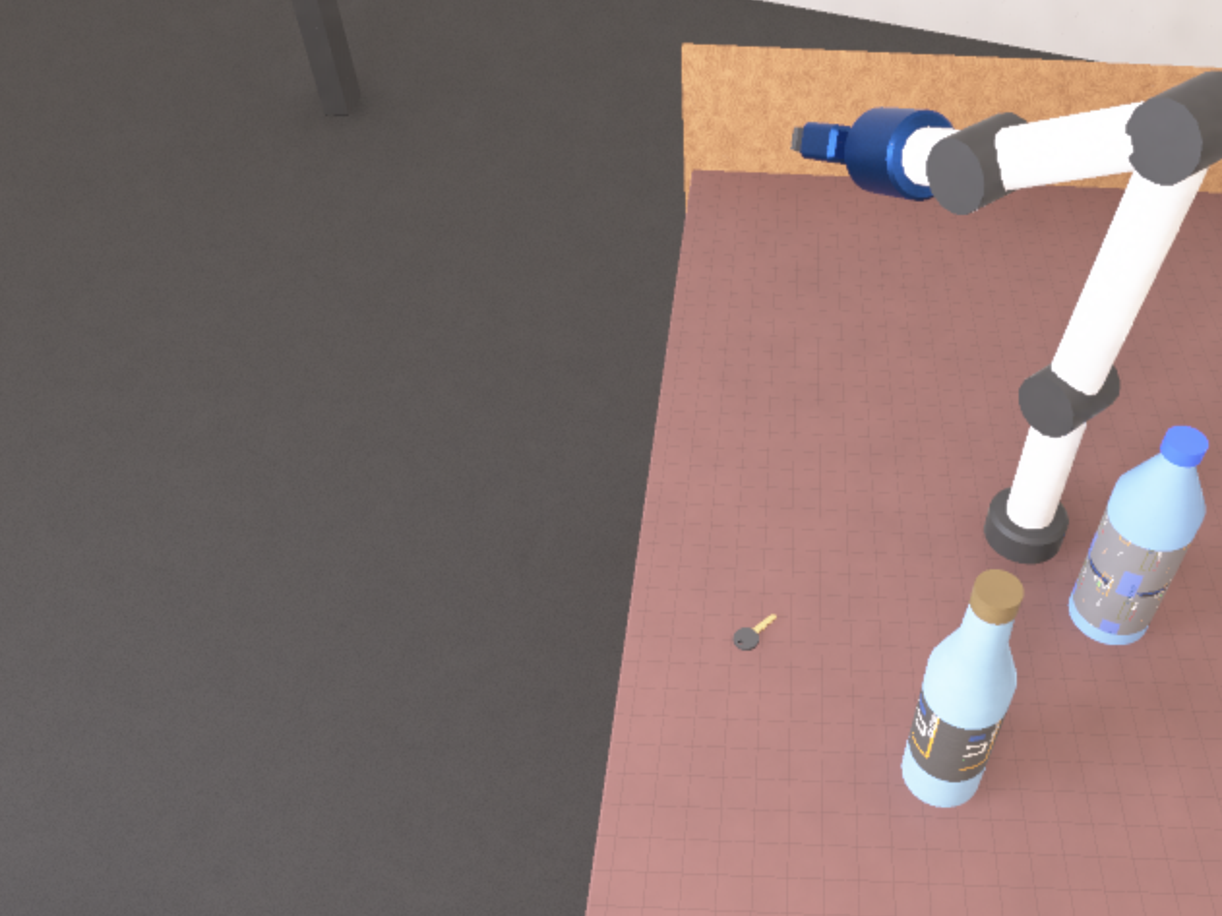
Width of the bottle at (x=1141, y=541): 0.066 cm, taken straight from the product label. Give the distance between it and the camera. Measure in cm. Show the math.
0.066 cm can't be right, so I'll go by the picture.
True size ~ 6.6 cm
Endpoints: (1105, 514), (1184, 554)
Size in the image = sqrt((1184 - 1105)**2 + (554 - 514)**2) = 89 px
Focal length ~ 1060 px
Distance from the camera = focal length * true size / size in the image = 1060 * 6.6 / 89 = 78.6 cm
